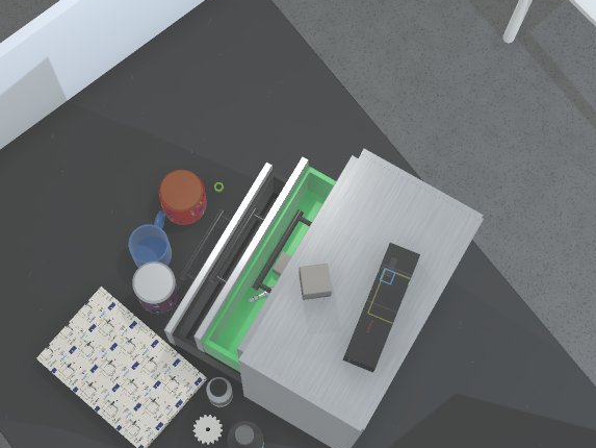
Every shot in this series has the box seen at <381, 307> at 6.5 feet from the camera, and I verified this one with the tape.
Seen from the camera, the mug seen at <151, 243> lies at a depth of 8.2 feet.
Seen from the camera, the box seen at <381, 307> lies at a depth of 6.5 feet.
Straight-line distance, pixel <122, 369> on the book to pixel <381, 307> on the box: 2.1 feet.
